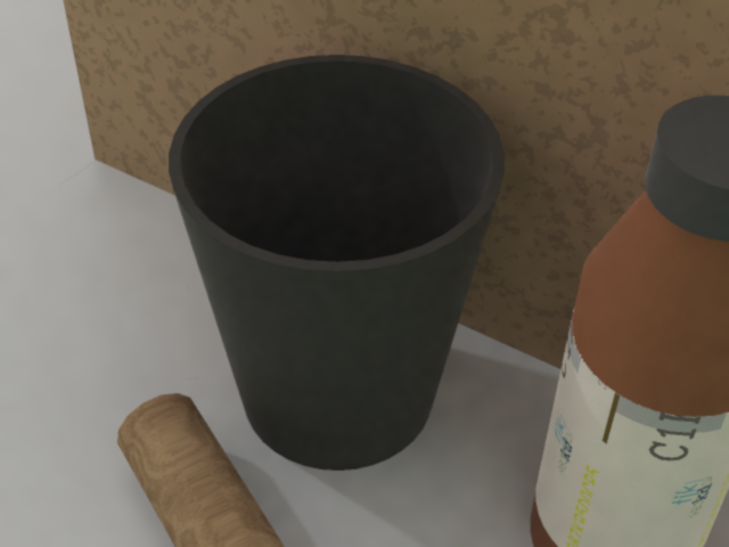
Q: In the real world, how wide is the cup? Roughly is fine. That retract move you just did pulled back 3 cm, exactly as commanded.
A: Close to 8 cm.
